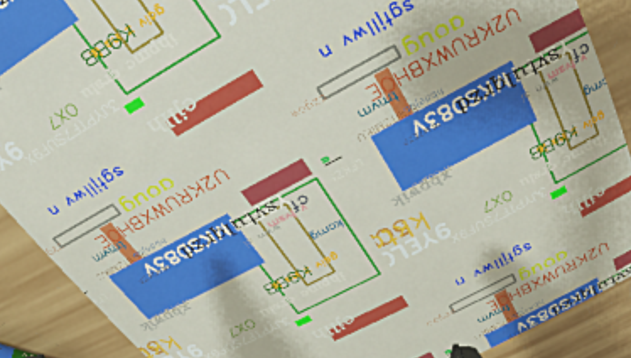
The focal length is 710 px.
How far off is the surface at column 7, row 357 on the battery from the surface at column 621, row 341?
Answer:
Approx. 0.276 m
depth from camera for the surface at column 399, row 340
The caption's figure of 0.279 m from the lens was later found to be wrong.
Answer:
Approx. 0.294 m
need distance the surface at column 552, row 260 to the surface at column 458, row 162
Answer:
Approx. 0.067 m
